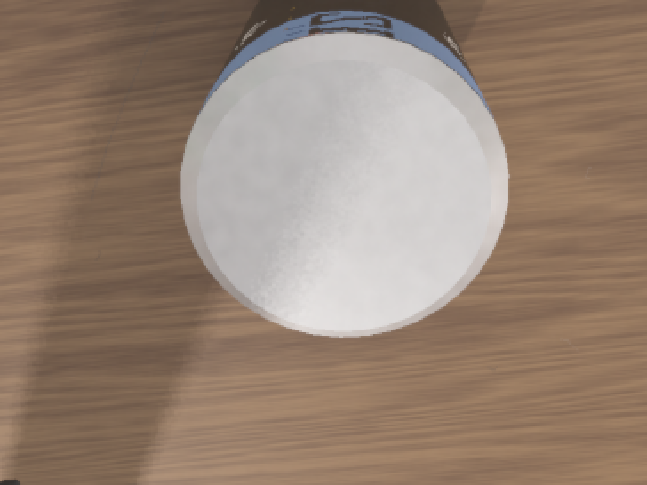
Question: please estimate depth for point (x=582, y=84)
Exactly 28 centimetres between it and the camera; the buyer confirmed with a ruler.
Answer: 28 centimetres

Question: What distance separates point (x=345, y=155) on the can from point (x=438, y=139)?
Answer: 2 centimetres

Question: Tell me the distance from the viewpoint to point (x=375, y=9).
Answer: 18 centimetres

